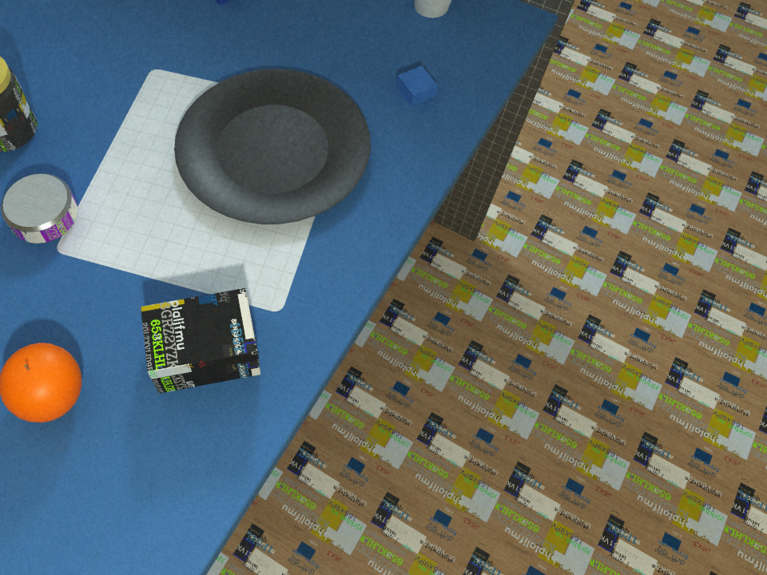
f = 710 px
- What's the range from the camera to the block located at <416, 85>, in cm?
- roughly 94.1 cm
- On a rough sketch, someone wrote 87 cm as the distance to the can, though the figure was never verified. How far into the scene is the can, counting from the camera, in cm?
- roughly 84.9 cm
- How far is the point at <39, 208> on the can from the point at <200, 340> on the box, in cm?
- roughly 28 cm
